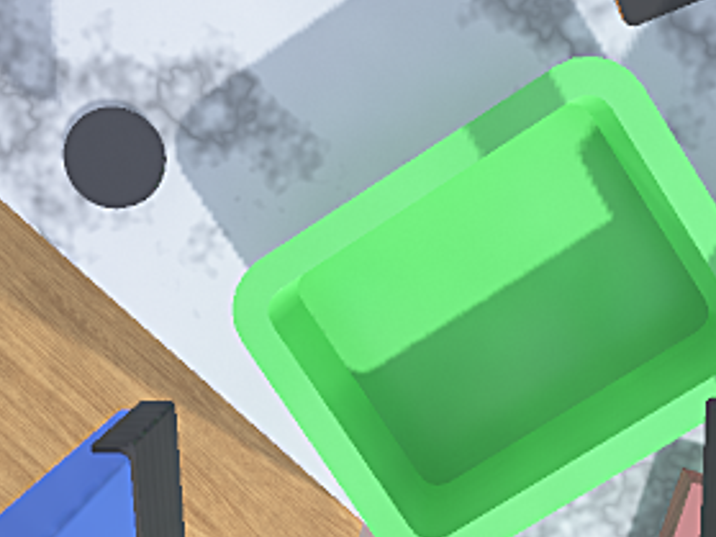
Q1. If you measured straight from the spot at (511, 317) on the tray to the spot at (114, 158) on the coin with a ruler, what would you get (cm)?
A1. About 10.3 centimetres

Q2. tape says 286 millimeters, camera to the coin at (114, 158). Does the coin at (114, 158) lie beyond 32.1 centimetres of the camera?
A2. No

